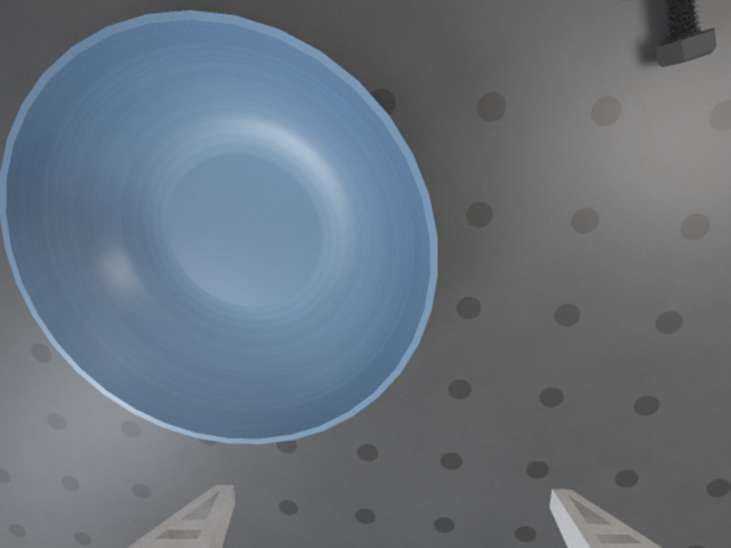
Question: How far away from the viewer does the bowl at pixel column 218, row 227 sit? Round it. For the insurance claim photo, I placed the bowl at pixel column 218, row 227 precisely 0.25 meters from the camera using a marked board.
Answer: 0.25 meters

